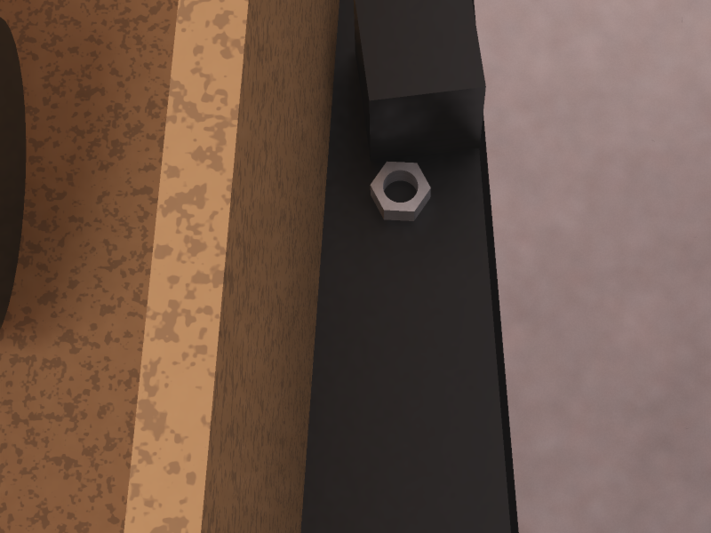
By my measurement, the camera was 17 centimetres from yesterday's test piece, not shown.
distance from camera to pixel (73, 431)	48 centimetres
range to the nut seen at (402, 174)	50 centimetres
